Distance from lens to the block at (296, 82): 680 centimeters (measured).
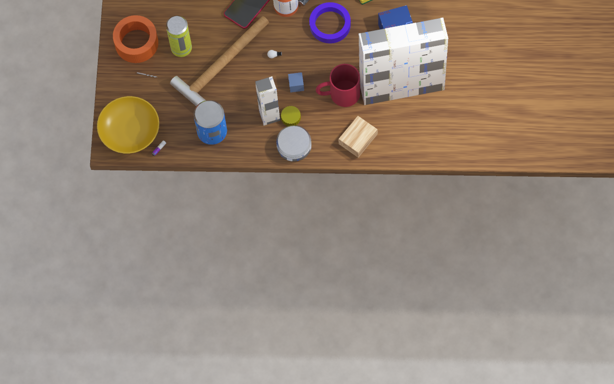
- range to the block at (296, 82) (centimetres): 680
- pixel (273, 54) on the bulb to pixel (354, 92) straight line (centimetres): 34
